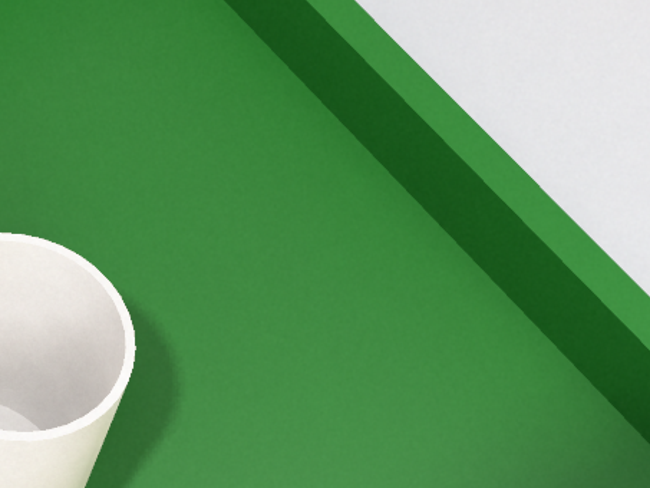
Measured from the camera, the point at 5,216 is 76.1 cm away.
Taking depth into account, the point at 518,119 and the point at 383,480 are 16.3 cm apart.
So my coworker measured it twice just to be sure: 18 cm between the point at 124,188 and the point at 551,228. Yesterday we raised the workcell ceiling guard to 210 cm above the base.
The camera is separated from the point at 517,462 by 70.9 cm.
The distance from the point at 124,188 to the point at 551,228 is 18 cm.
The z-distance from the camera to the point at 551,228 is 66.9 cm.
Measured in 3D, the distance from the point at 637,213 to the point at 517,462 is 11.4 cm.
